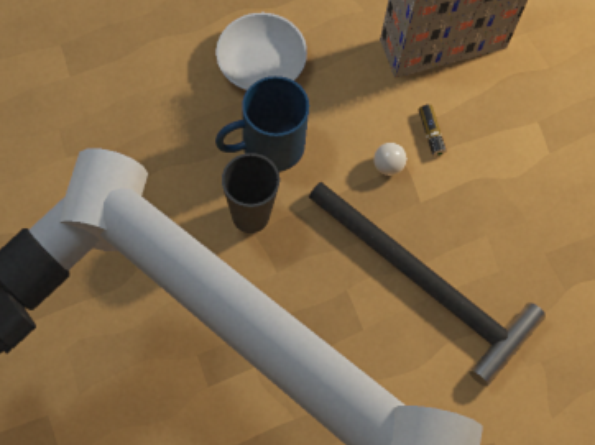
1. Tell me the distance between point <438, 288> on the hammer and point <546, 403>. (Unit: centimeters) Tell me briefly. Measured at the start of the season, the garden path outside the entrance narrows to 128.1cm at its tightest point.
Around 18.1cm.
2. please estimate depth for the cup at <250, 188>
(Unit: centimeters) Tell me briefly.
Approximately 125.3cm.
